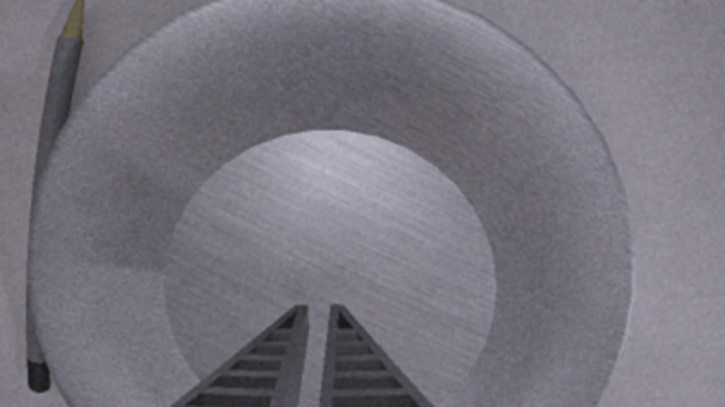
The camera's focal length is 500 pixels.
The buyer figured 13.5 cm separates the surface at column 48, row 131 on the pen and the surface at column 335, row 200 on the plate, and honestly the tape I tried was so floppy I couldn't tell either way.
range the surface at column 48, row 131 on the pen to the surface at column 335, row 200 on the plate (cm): 9.6
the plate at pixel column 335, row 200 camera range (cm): 15.1
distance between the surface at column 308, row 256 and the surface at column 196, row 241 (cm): 3.6
